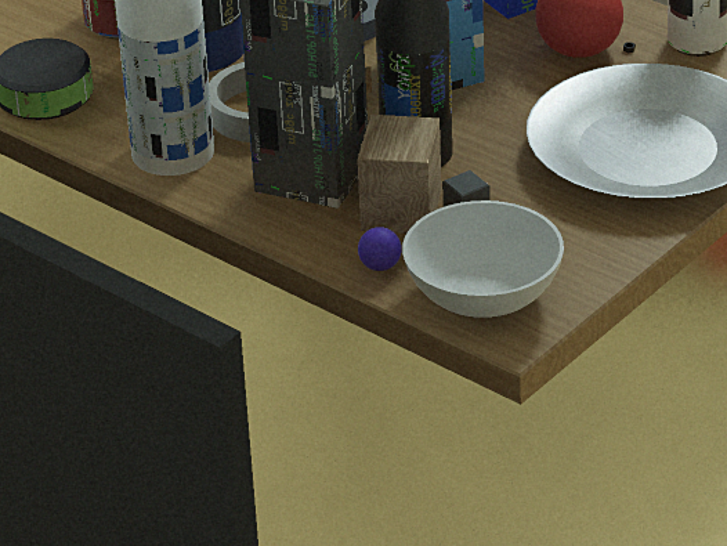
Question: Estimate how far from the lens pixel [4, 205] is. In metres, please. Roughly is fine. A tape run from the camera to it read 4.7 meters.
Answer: 4.7 meters.

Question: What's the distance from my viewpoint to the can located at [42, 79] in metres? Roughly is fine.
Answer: 2.9 meters.

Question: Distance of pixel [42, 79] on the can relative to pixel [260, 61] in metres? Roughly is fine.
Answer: 0.3 meters.

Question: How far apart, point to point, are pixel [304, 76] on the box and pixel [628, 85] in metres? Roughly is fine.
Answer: 0.4 meters.

